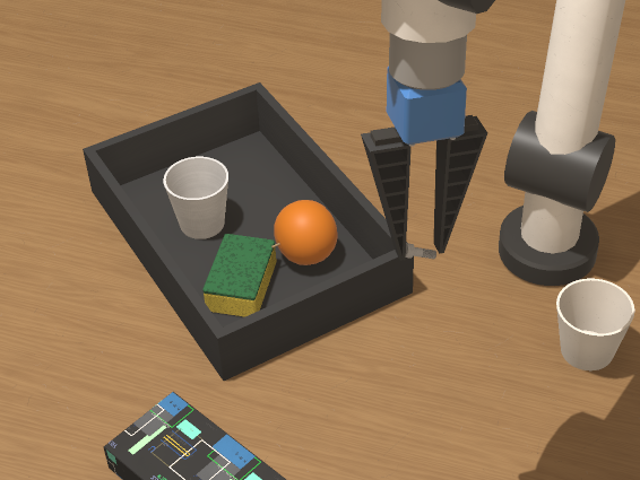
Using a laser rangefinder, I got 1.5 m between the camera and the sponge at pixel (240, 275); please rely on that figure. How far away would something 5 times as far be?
7.5 m
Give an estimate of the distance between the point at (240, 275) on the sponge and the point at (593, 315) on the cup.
0.42 m
